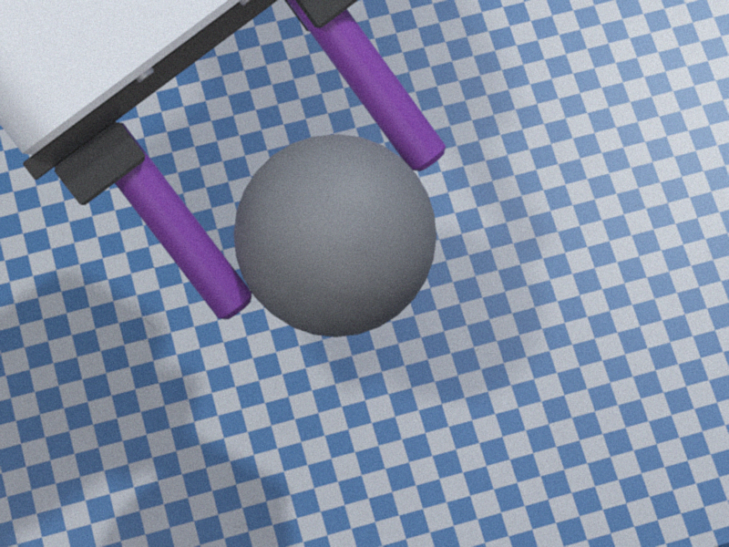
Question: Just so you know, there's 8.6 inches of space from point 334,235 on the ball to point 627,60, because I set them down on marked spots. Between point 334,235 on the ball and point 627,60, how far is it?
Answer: 8.6 inches

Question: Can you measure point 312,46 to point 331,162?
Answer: 7.1 inches

